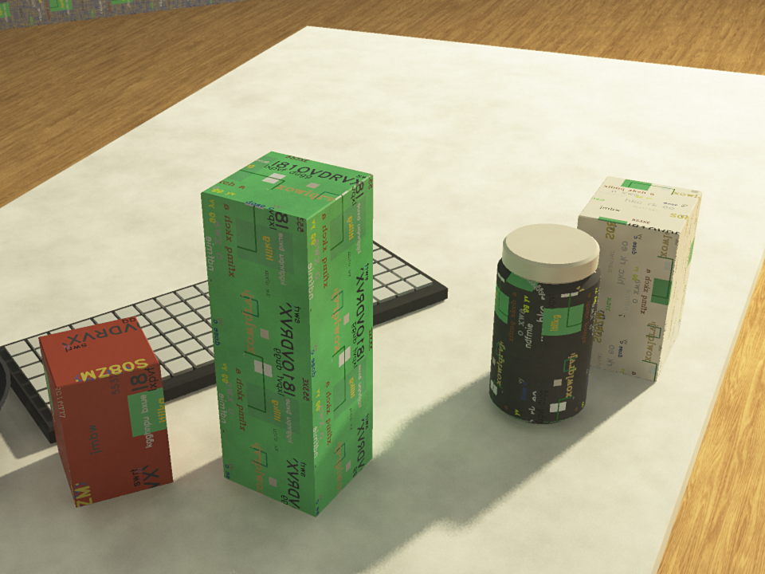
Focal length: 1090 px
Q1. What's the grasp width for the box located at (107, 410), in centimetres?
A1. 7

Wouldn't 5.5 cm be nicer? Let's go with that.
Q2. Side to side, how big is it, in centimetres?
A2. 7

